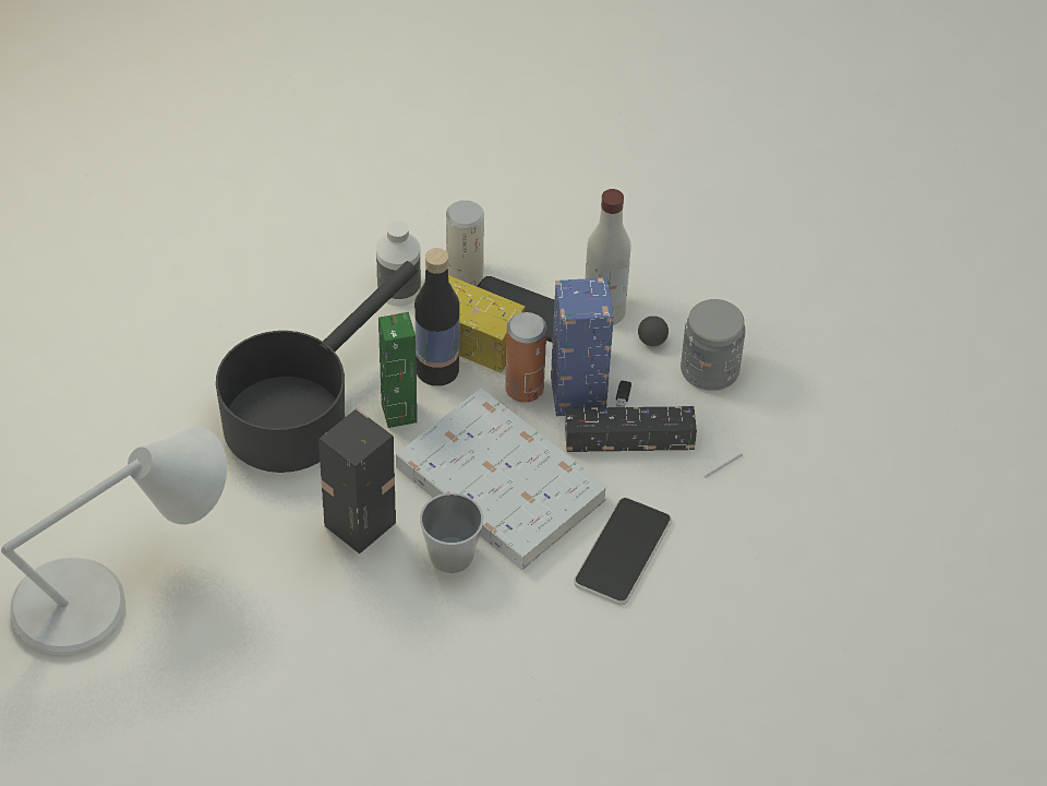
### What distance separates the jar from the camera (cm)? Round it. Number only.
323

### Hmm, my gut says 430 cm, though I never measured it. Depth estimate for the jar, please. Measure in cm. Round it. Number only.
323

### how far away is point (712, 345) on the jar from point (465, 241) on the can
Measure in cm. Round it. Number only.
38

